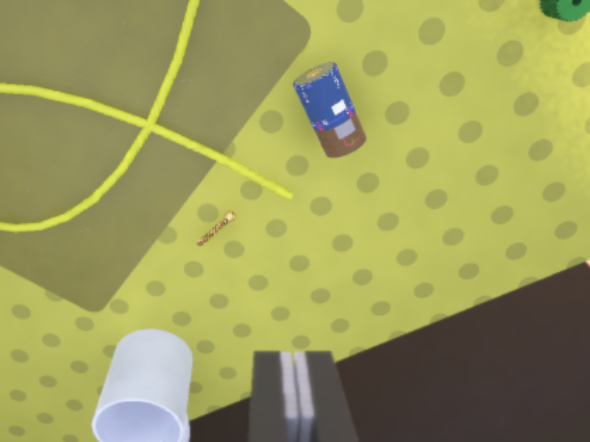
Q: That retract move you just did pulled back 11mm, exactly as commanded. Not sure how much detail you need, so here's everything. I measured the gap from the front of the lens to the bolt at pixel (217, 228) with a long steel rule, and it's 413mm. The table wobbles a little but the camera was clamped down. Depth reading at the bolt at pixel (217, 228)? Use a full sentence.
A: The distance between the lens and the bolt at pixel (217, 228) is 413mm.
